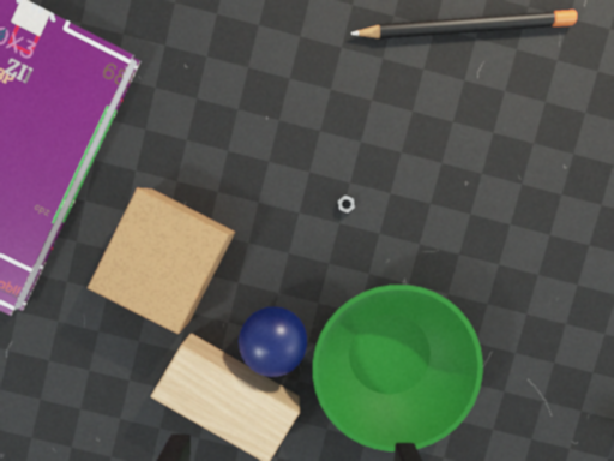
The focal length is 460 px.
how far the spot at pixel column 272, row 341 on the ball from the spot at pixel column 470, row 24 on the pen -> 23.1 cm
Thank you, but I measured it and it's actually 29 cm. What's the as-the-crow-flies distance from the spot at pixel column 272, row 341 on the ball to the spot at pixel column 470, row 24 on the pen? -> 29 cm
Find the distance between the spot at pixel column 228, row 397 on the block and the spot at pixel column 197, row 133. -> 21.3 cm
